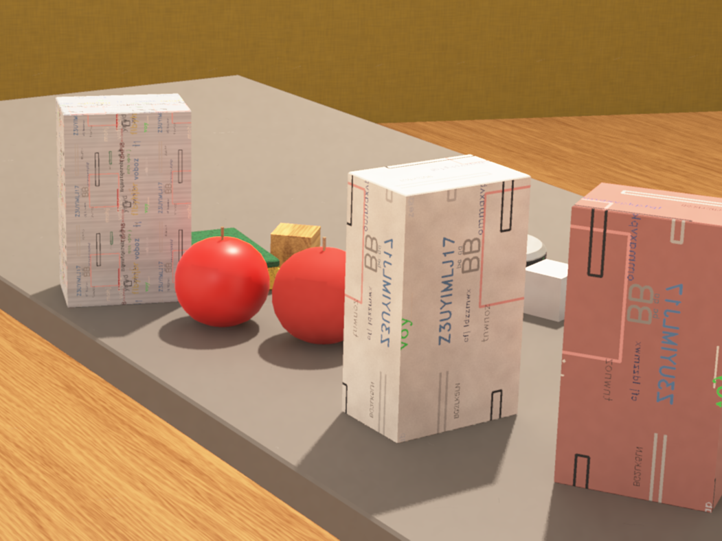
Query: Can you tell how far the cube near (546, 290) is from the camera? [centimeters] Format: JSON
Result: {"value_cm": 143.9}
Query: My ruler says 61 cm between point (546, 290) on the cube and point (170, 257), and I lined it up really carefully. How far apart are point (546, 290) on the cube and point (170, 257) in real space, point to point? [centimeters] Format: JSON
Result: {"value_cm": 61}
